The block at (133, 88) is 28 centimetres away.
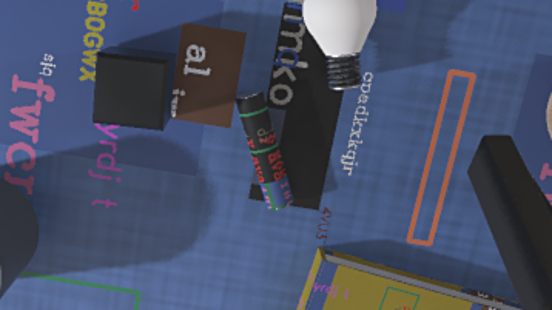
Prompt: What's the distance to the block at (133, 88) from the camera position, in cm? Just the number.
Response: 28

